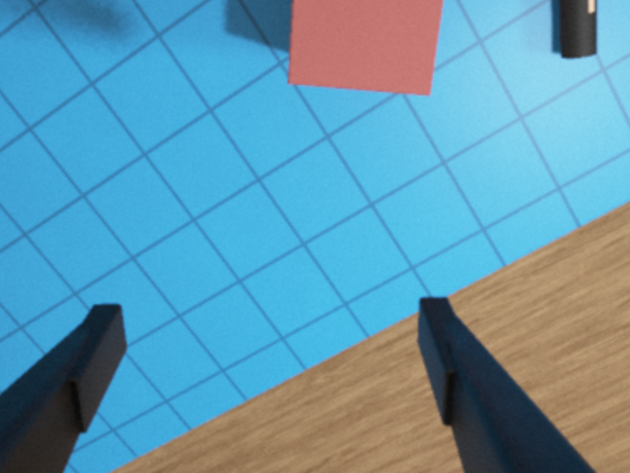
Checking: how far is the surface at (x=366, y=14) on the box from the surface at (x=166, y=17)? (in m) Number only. 0.138
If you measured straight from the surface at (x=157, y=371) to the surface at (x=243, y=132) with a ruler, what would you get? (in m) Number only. 0.18
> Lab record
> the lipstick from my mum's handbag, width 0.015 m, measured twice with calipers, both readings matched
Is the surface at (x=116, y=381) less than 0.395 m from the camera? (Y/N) N
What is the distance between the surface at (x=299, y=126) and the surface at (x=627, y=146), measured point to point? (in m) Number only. 0.187
